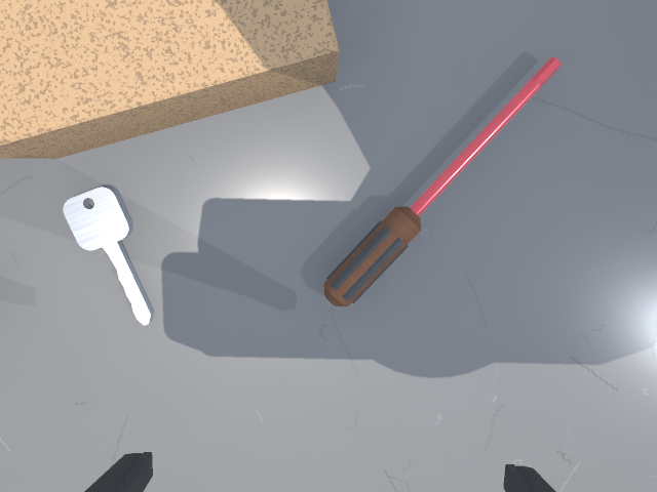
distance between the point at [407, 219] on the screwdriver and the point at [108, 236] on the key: 4 inches
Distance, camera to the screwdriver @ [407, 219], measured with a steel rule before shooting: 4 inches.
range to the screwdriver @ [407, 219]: 4 inches
